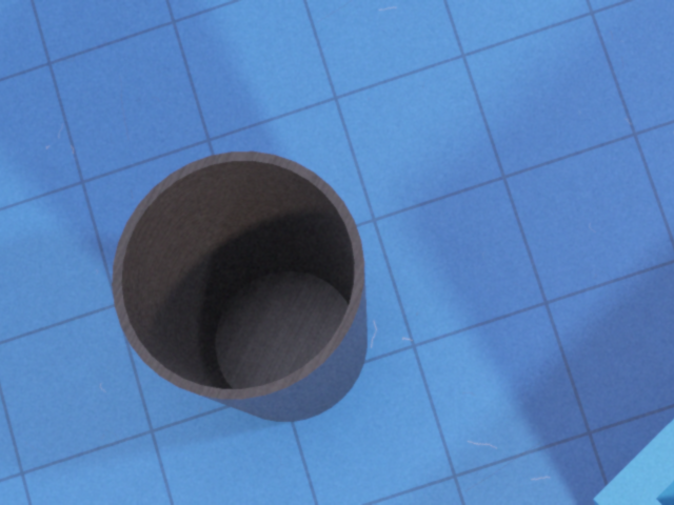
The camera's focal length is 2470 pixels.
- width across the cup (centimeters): 7.6
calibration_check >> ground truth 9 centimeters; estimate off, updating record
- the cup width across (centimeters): 9
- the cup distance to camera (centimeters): 97.3
